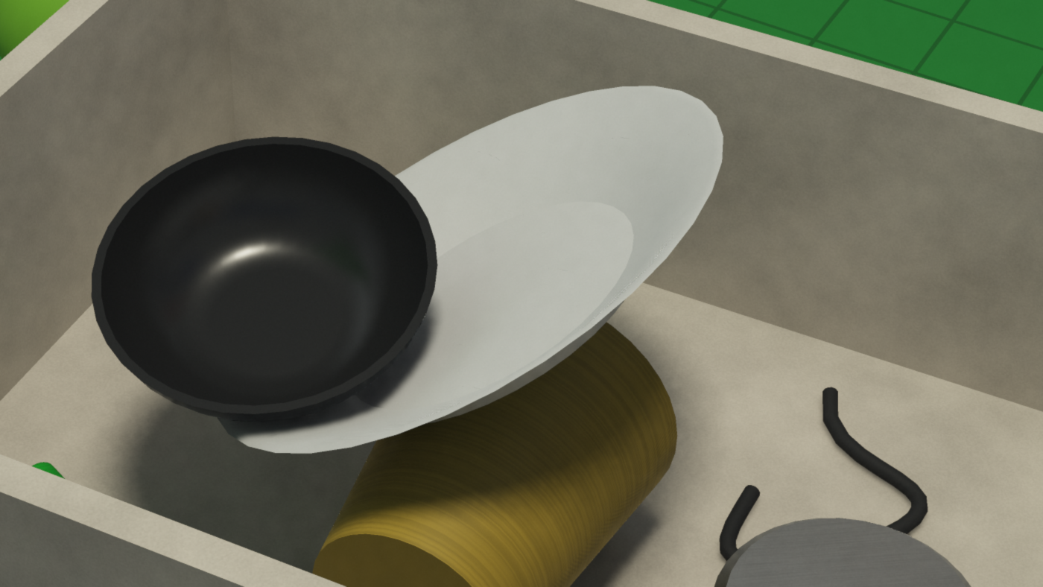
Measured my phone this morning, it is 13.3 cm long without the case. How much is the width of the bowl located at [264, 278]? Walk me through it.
Distance ≈ 68.5 cm
Opposite edges: (91, 296), (437, 263)
Span in pixels = sqrt((437 - 91)^2 + (296 - 263)^2) = 348 px
Focal length ≈ 2240 px
Actual span = distance * span in pixels / focal length = 68.5 * 348 / 2240 = 10.6 cm
